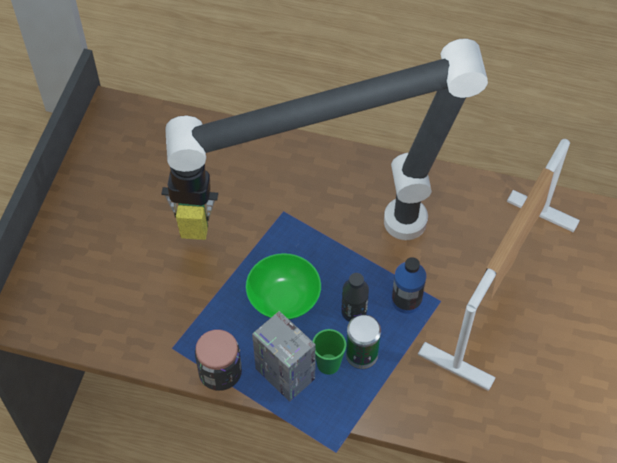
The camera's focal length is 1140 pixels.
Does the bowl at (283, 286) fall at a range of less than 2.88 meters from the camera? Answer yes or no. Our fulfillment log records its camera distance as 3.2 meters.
no
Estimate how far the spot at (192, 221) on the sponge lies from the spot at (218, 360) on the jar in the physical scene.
0.43 meters
